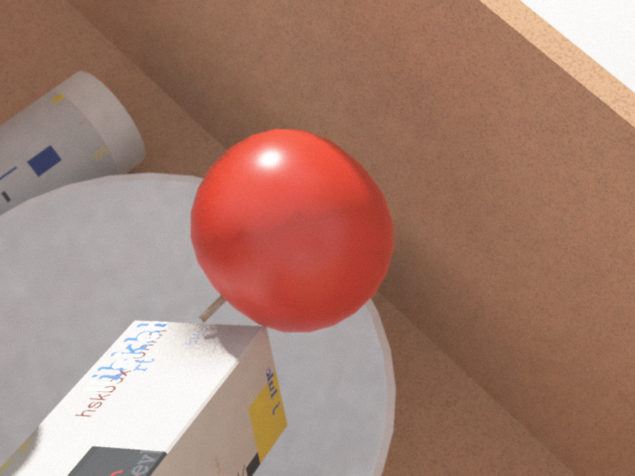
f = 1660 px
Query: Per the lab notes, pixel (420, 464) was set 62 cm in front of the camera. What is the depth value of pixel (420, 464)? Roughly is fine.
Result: 62 cm
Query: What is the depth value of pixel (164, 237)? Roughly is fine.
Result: 64 cm
